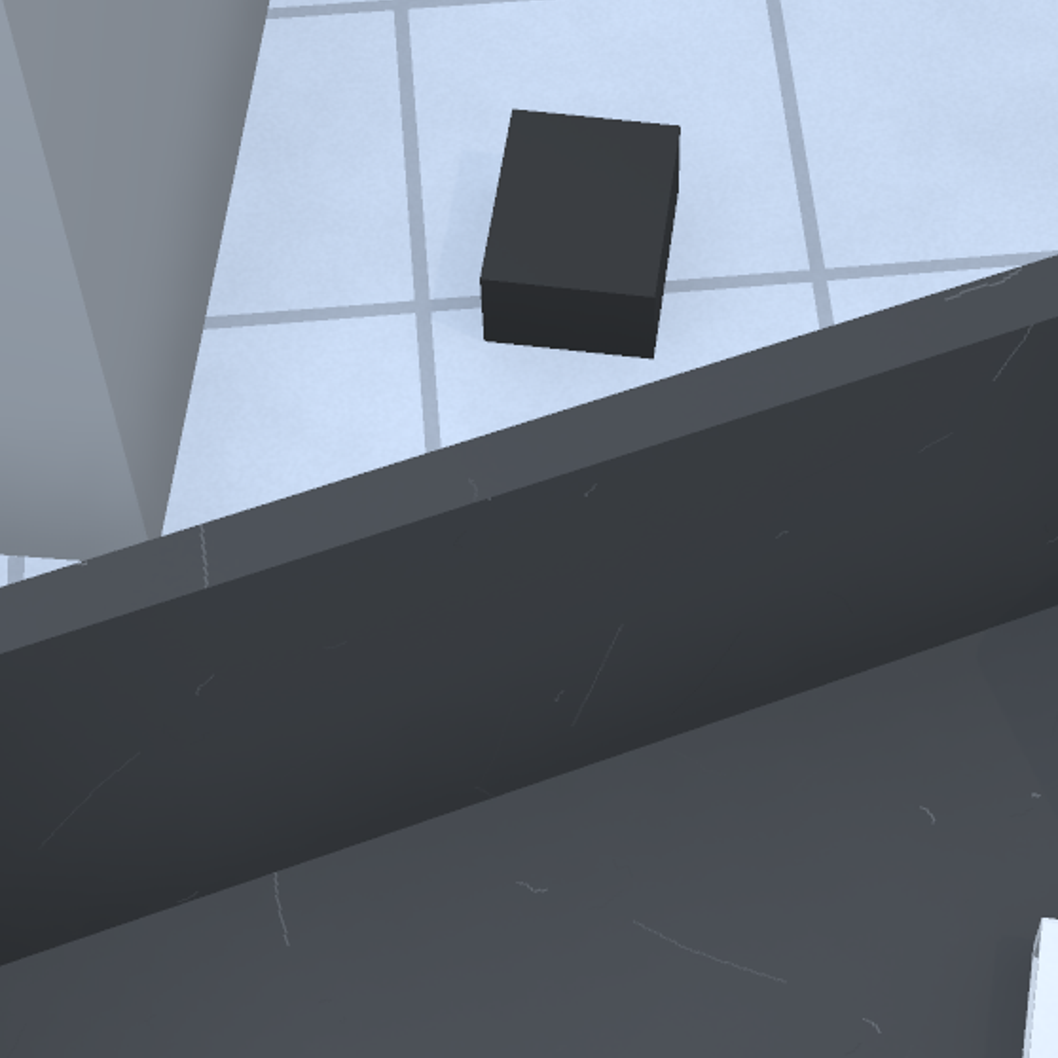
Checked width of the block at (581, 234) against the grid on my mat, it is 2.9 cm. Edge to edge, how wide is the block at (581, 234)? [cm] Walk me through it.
Physical span = 2.9 cm (as stated)
So the width is 2.9 cm.
